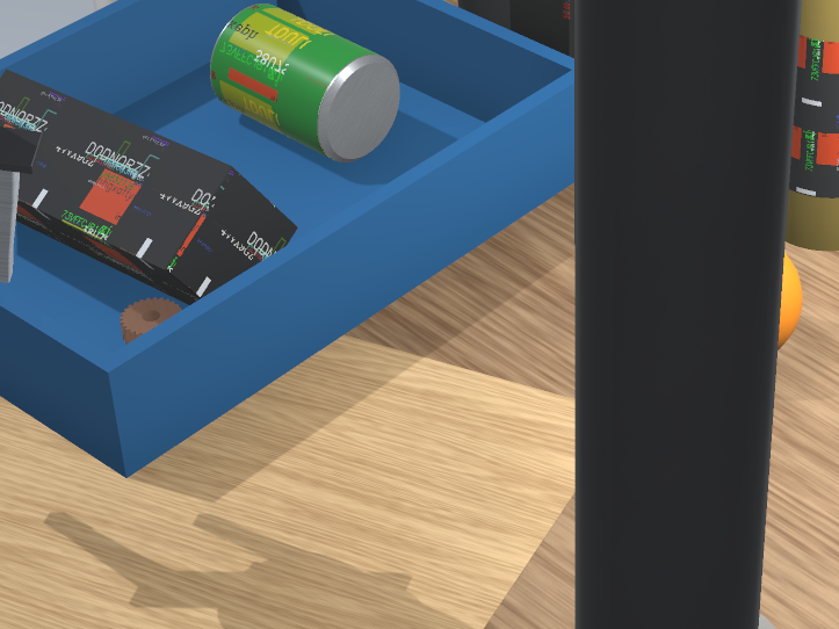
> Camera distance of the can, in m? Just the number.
1.48
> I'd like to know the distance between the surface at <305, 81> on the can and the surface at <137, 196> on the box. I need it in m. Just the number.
0.19
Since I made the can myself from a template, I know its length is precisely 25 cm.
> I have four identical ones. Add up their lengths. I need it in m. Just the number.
1
